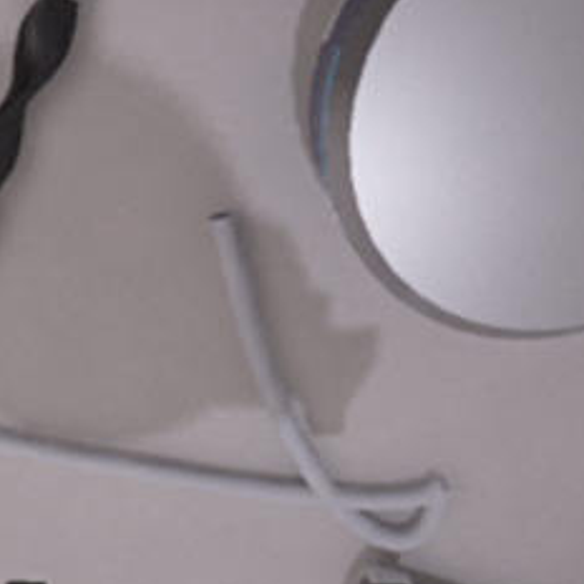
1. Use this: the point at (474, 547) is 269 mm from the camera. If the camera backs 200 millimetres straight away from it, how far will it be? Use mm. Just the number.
469
